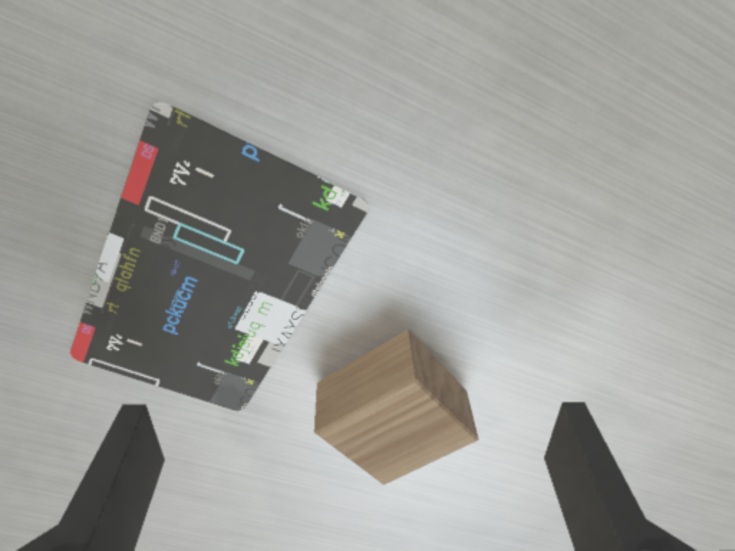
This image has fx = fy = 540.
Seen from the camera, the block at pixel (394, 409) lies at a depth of 14.6 centimetres.
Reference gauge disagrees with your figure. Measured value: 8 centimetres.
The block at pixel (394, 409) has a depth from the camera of 8 centimetres.
